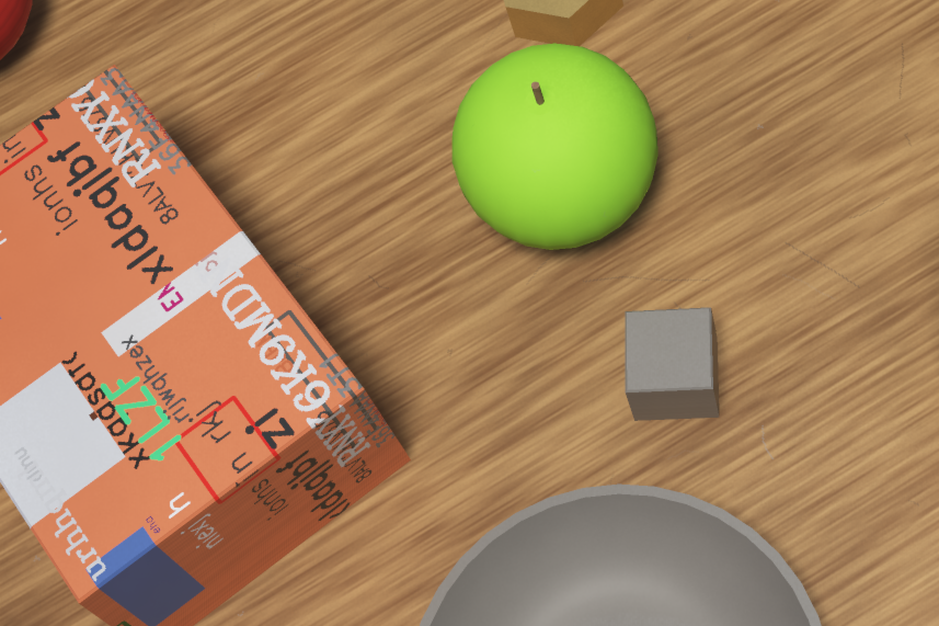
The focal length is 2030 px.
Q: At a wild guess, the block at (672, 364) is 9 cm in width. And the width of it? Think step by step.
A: Depth ≈ 60.6 cm
Opposite edges: (626, 365), (716, 362)
Span in the image = √((716 − 626)² + (365 − 362)²) = 90 px
Physical span = depth × span in the image ÷ focal length = 60.6 × 90 ÷ 2030 = 2.7 cm
